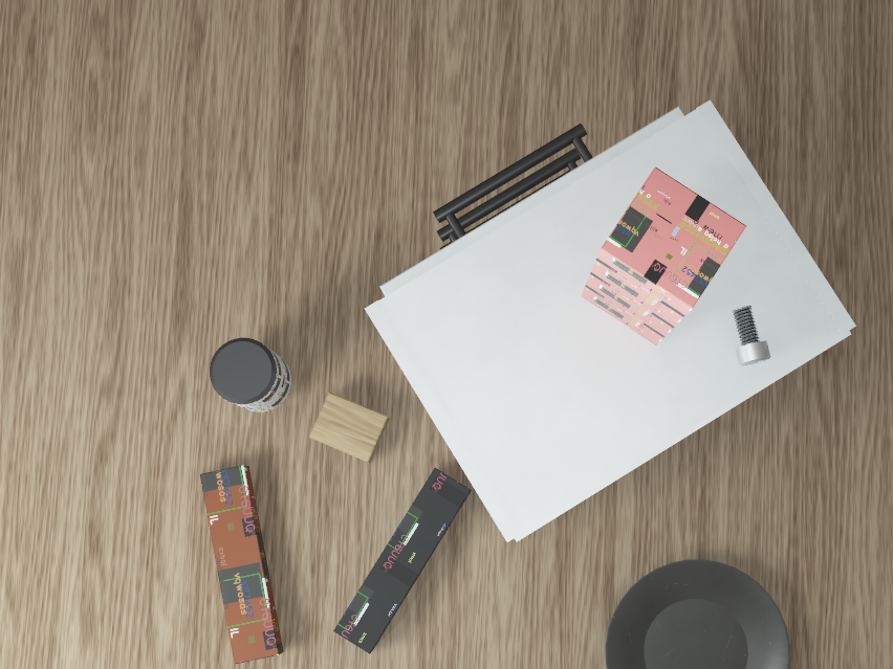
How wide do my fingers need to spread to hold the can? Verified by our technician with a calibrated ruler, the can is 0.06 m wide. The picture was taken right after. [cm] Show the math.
Real size ≈ 6.0 cm (as stated)
So the width is 6.0 cm.
